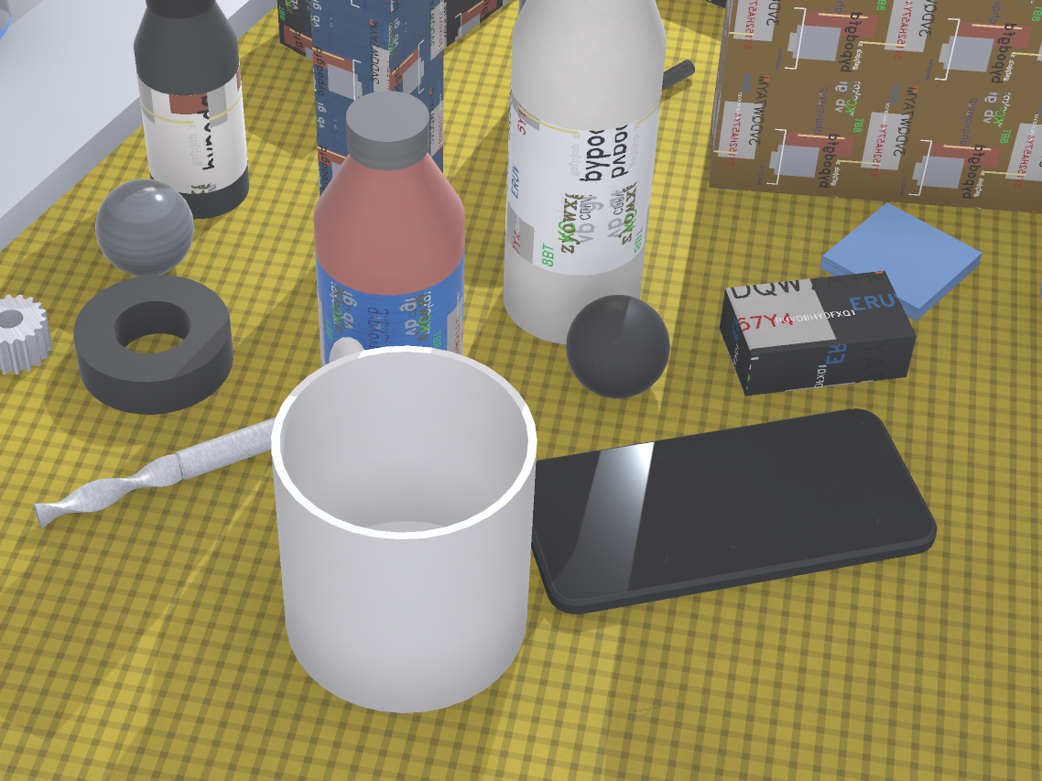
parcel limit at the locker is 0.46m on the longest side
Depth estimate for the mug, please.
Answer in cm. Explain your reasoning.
Actual size ~ 8.8 cm
Edges: (276, 519), (531, 534)
Size in the image = sqrt((531 - 276)**2 + (534 - 519)**2) = 255 px
Focal length ~ 1960 px
Distance = focal length * actual size / size in the image = 1960 * 8.8 / 255 = 67.6 cm
